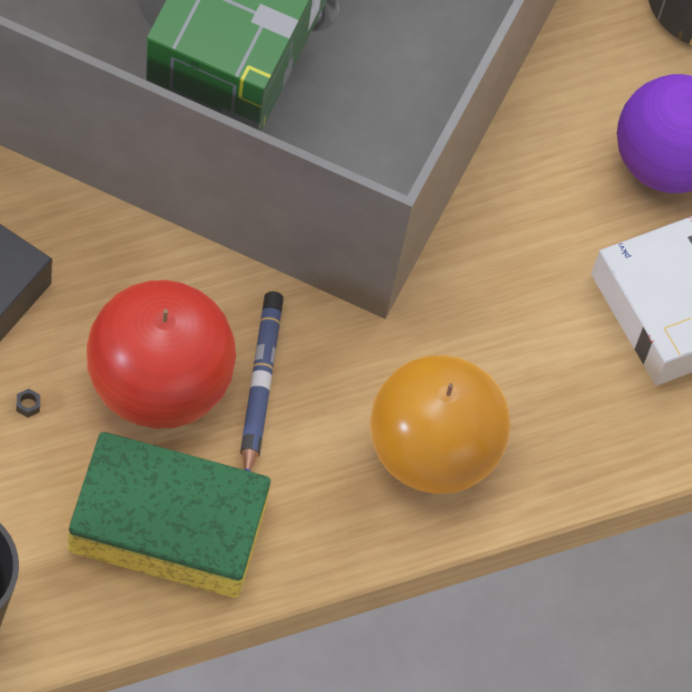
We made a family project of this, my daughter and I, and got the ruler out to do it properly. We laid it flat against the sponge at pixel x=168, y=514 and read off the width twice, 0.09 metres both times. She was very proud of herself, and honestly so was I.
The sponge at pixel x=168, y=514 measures 0.09 metres across.
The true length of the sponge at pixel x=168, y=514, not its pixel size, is 0.13 metres.
